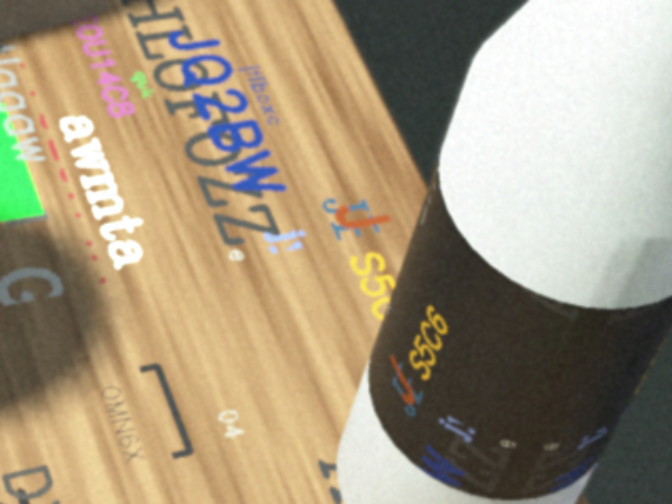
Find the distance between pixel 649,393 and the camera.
1289mm
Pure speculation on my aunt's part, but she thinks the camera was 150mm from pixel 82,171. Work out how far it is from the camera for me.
521mm
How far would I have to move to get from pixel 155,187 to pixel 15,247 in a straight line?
44mm
